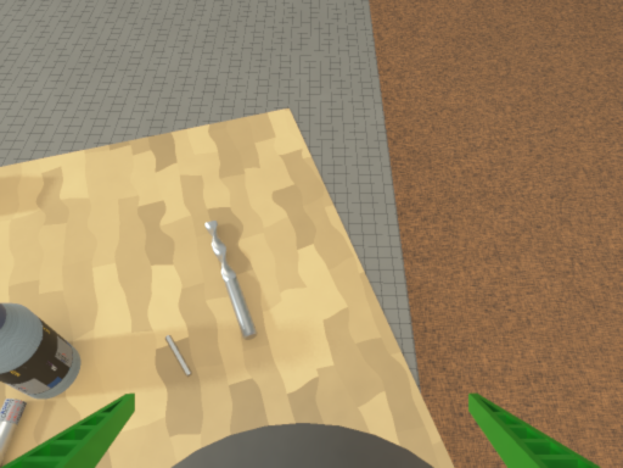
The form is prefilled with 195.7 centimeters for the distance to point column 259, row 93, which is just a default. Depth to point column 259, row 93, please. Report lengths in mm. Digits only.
548
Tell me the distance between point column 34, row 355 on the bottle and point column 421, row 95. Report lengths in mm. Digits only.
1447
